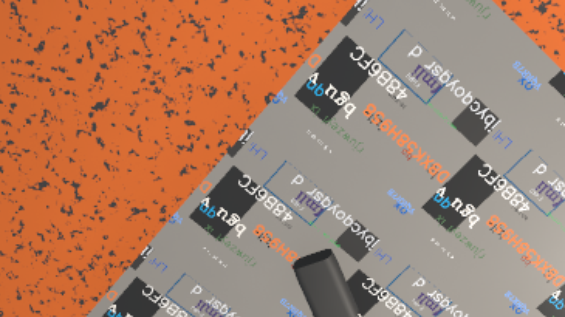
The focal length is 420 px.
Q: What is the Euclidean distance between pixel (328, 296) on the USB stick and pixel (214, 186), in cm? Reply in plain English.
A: Taking depth into account, pixel (328, 296) on the USB stick and pixel (214, 186) are 6.7 centimeters apart.
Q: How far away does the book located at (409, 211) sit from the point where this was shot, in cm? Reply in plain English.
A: Measured from the camera, the book located at (409, 211) is 17.3 centimeters away.
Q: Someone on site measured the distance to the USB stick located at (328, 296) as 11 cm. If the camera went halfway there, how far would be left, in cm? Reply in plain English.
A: Going by the figure you gave, it's 5.5 centimeters.
